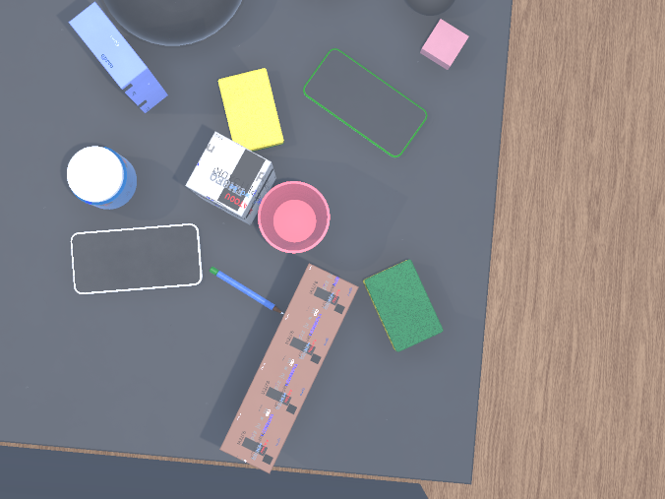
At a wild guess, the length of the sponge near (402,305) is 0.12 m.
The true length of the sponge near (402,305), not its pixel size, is 0.1 m.
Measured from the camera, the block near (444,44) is 1.46 m away.
